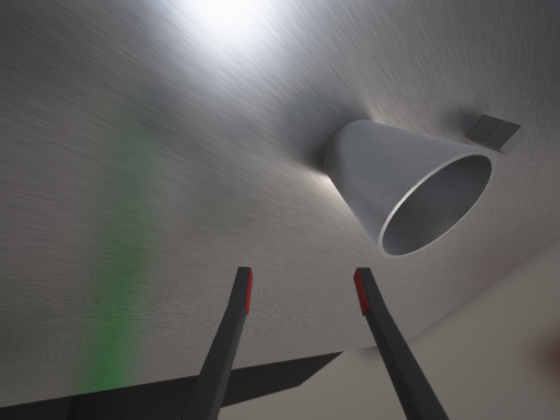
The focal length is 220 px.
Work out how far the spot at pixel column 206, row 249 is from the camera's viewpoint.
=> 21.1 cm
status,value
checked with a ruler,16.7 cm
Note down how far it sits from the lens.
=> 16.7 cm
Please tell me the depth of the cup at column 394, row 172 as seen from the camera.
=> 10 cm
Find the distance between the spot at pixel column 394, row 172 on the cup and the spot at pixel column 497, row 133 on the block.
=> 15.2 cm
